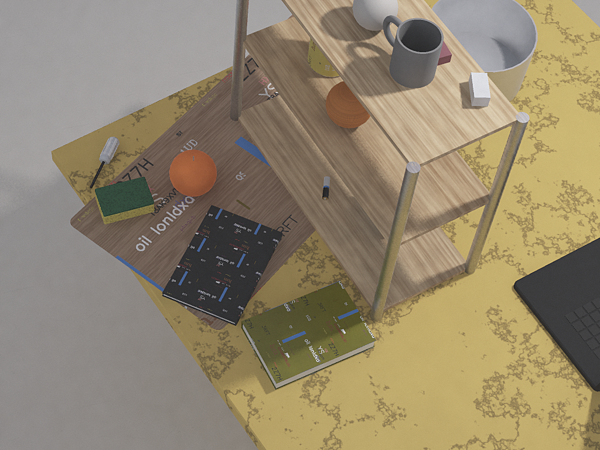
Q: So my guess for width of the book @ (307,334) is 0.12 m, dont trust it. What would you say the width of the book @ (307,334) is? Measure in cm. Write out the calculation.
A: Distance from the camera ≈ 213.1 cm
Opposite edges: (293, 299), (323, 369)
Size in pixels = √((323 - 293)² + (369 - 299)²) = 76 px
Focal length ≈ 1330 px
Real size = distance from the camera · size in pixels / focal length = 213.1 · 76 / 1330 = 12.2 cm
